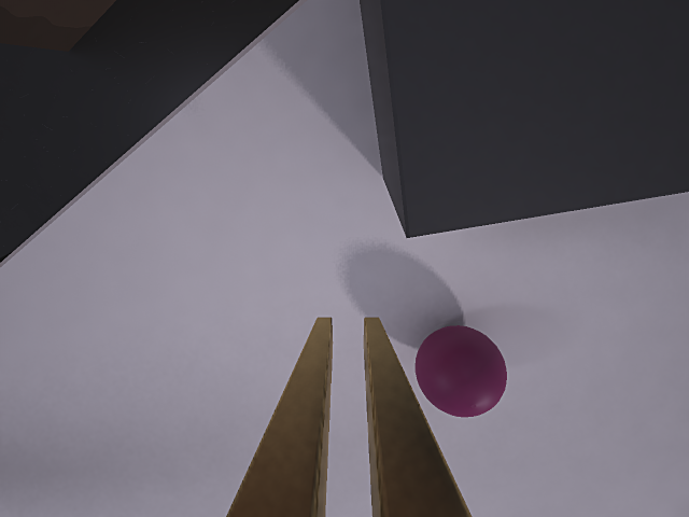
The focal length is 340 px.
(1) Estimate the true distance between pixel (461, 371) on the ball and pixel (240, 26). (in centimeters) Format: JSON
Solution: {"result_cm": 78.2}
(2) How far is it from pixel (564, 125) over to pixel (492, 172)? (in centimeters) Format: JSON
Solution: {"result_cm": 1.7}
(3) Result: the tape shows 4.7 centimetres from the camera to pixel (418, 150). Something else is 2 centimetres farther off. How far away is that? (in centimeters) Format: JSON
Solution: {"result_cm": 6.7}
